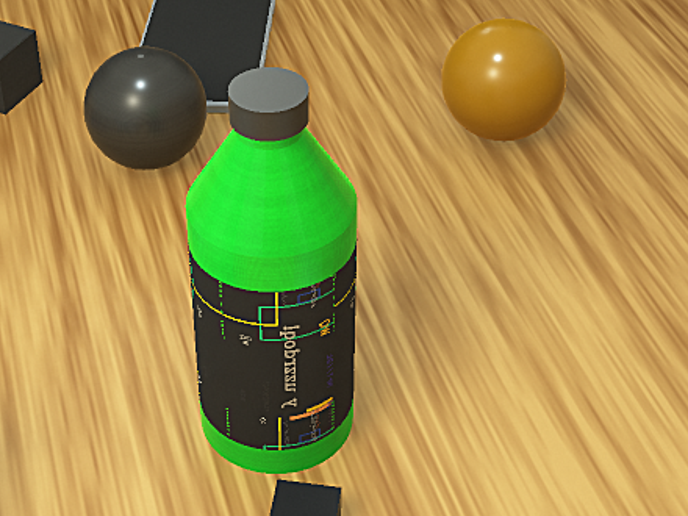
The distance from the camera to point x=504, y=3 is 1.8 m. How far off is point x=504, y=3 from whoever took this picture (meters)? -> 1.8
